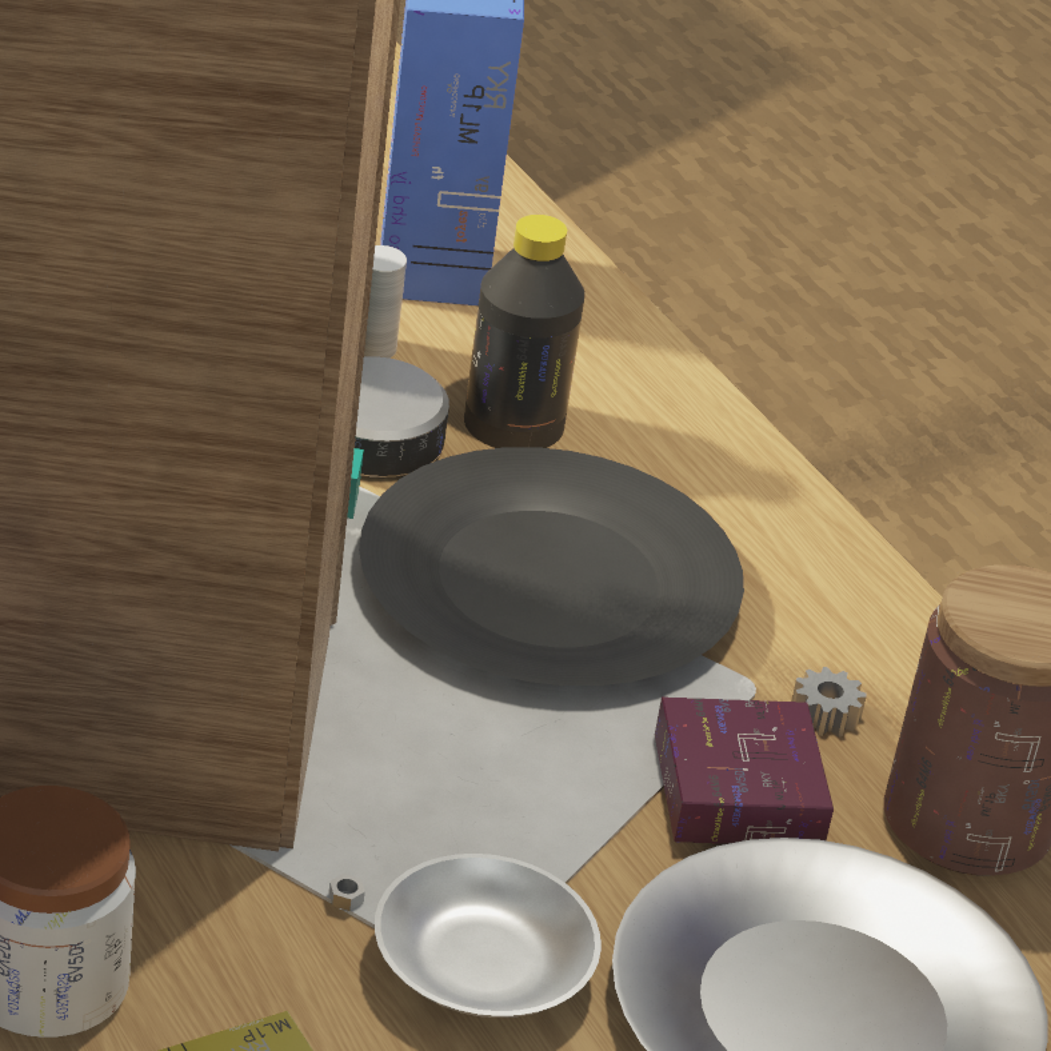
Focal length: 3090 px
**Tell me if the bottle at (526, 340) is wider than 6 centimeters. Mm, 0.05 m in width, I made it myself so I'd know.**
Nope

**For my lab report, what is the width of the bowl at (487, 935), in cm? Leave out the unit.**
9

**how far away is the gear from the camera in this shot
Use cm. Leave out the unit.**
136

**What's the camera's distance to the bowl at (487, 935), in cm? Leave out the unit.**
125

